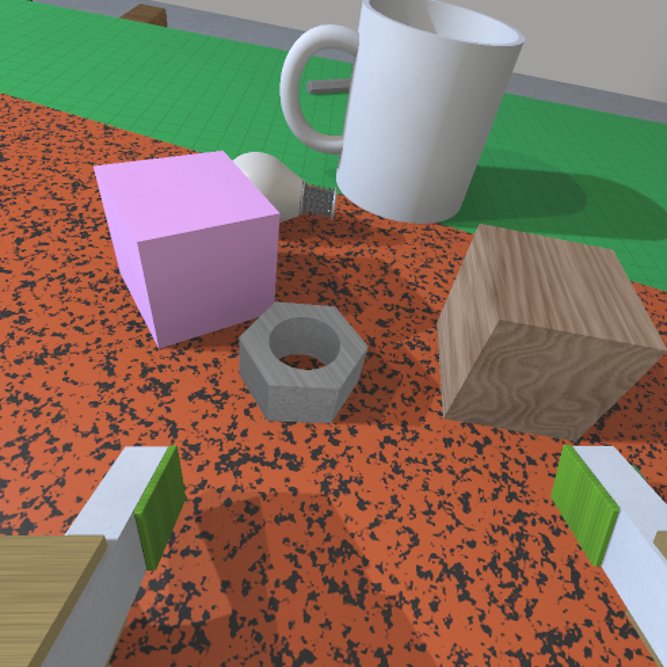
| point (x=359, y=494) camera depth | 5.6 inches. |
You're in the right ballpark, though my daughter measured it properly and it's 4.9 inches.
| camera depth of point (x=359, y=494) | 4.9 inches. |
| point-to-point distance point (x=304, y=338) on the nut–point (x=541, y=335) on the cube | 2.9 inches. |
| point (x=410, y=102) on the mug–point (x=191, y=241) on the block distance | 4.6 inches. |
